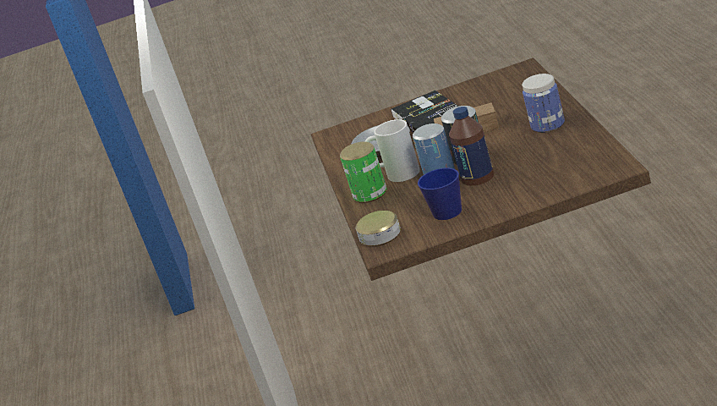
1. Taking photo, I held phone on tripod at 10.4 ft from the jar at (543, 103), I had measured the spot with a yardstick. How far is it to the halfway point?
5.2 ft
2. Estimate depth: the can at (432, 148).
roughly 10 ft
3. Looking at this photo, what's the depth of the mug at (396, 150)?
roughly 10.4 ft
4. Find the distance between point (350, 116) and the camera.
roughly 19 ft
